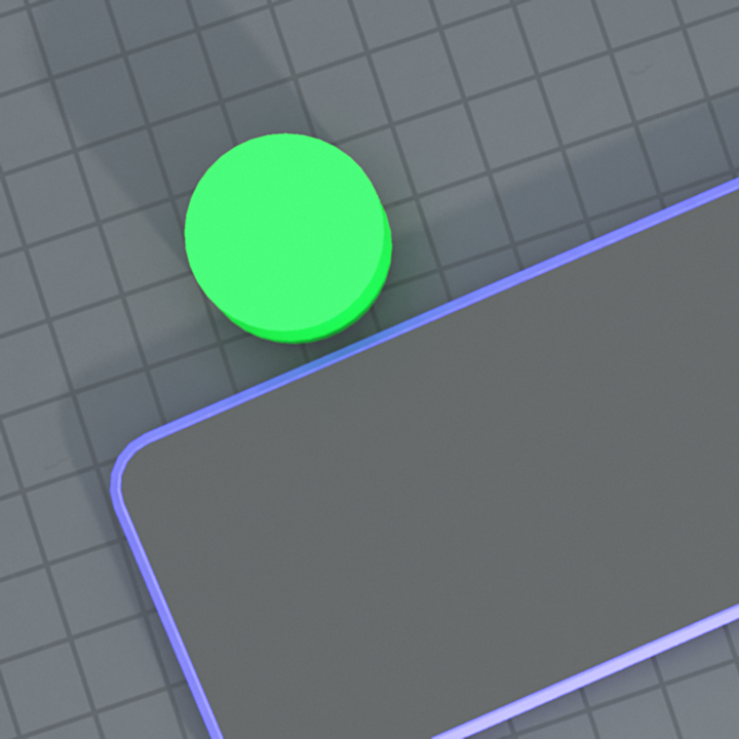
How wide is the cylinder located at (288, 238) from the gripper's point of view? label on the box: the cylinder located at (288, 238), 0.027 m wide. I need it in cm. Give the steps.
True span = 2.7 cm (as stated)
So the width is 2.7 cm.
